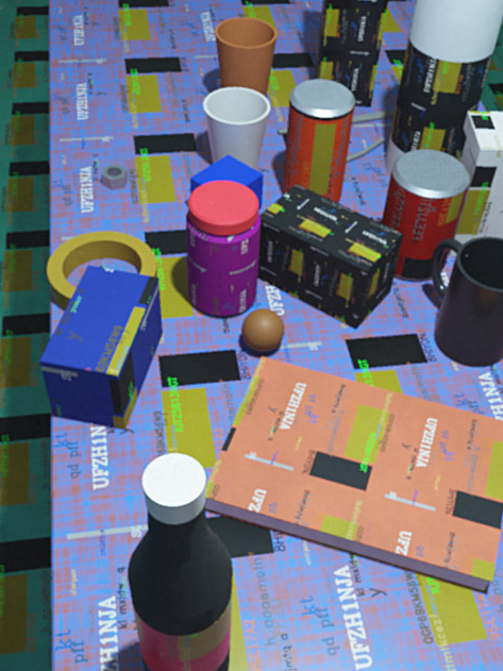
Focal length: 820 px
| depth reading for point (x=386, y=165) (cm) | 97.1 |
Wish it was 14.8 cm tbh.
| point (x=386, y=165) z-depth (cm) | 97.1 |
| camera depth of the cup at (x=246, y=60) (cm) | 96.8 |
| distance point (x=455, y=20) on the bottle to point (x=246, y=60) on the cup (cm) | 25.7 |
